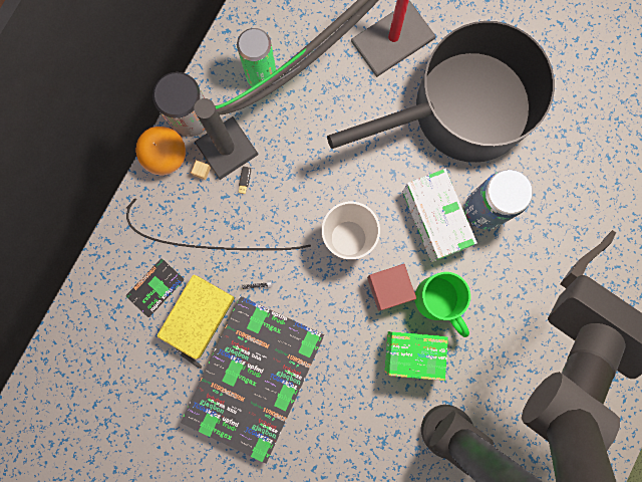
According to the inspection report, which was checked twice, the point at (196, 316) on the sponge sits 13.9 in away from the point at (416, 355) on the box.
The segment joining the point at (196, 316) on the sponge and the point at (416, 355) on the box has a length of 13.9 in.
